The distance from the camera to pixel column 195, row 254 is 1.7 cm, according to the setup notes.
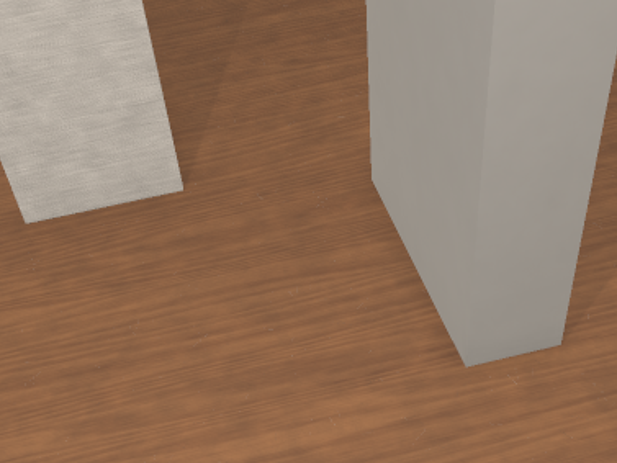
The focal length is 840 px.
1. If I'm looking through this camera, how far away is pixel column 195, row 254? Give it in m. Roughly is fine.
I think there's been a mix-up: it looks like 1.7m, not 1.7 cm.
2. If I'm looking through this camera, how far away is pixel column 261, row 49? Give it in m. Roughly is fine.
2.2m
